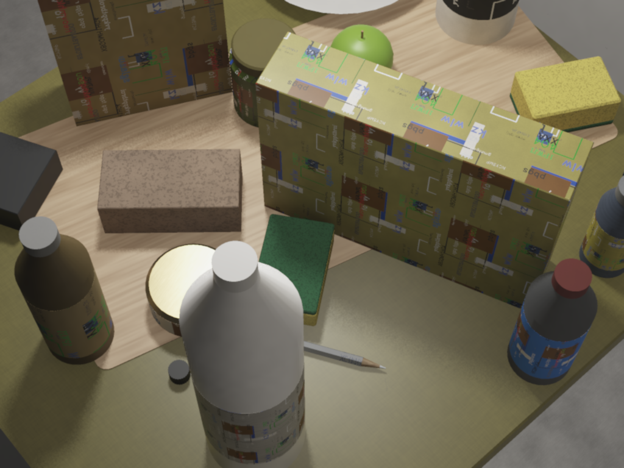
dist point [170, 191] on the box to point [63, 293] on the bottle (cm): 18.9
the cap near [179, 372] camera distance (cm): 101
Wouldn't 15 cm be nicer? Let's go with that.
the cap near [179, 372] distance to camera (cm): 101
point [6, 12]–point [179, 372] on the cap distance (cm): 140.1
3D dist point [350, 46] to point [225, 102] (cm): 14.5
